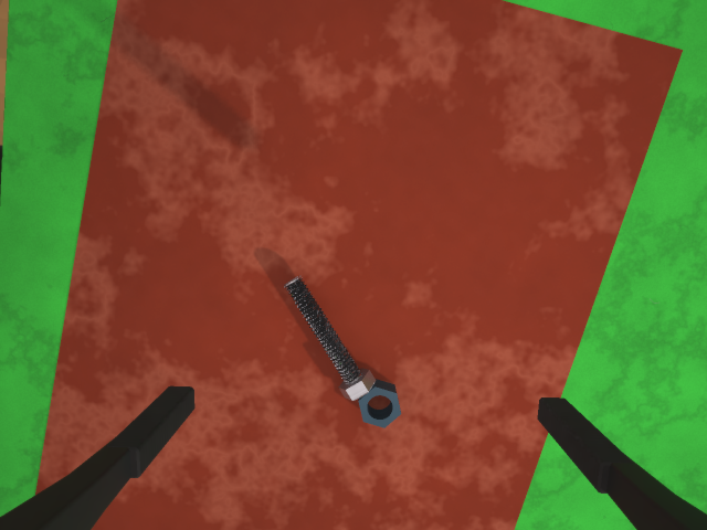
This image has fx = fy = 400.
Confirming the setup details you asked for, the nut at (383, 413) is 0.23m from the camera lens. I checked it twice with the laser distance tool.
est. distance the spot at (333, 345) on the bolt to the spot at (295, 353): 0.028m
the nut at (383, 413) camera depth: 0.23m
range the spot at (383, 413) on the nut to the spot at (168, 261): 0.149m
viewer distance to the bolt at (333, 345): 0.218m
